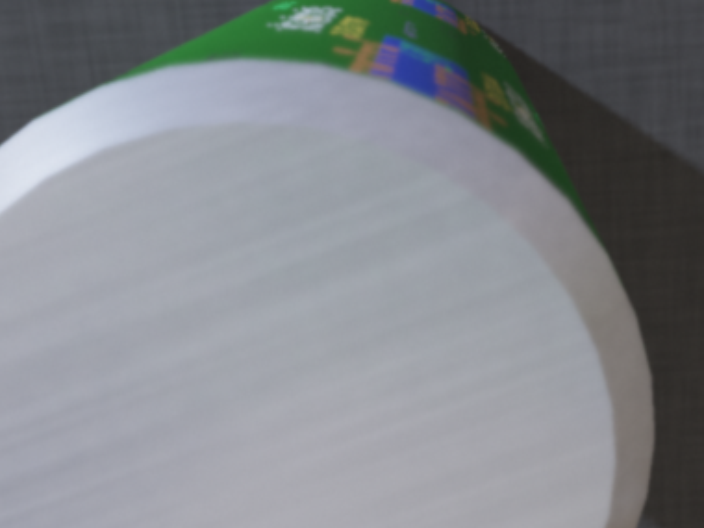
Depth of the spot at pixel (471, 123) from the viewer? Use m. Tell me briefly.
Looks like 0.082 meters.
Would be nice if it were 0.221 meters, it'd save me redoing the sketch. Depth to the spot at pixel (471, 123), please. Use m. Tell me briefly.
Somewhere near 0.082 meters.
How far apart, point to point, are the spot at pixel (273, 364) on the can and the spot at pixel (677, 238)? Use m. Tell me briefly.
About 0.139 meters apart.
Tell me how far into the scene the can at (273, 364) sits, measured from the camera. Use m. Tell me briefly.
0.086 meters, roughly.
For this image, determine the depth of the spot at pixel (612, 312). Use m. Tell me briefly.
Depth: 0.085 meters.
